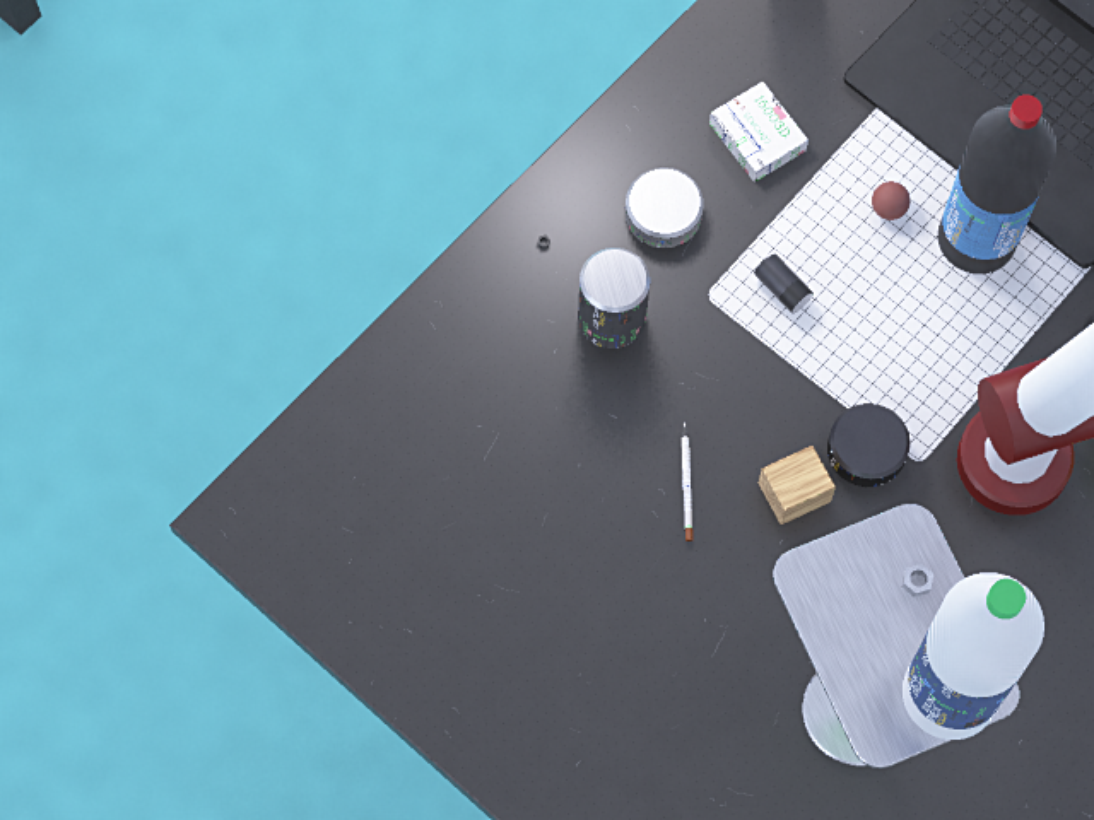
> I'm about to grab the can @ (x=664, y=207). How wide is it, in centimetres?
8
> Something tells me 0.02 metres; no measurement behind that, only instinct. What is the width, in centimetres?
8
